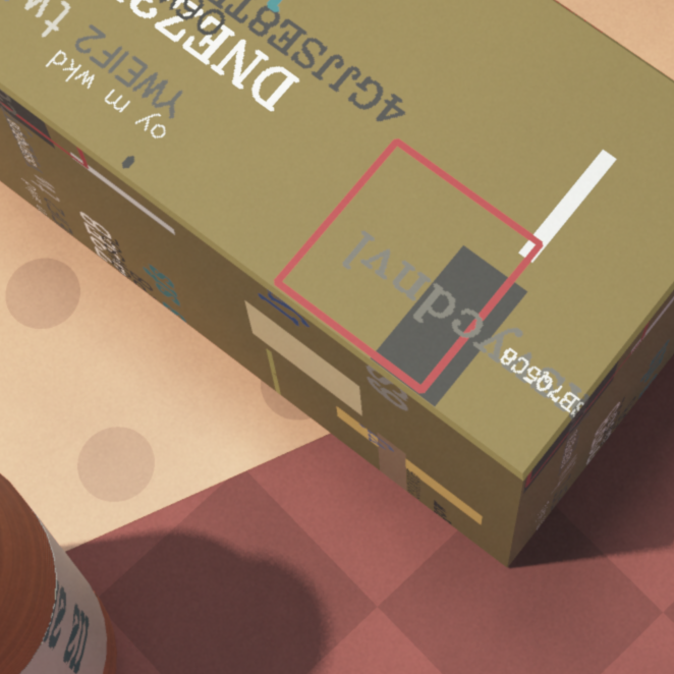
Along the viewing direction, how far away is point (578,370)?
roughly 0.357 m
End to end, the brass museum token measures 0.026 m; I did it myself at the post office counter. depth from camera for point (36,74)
roughly 0.378 m
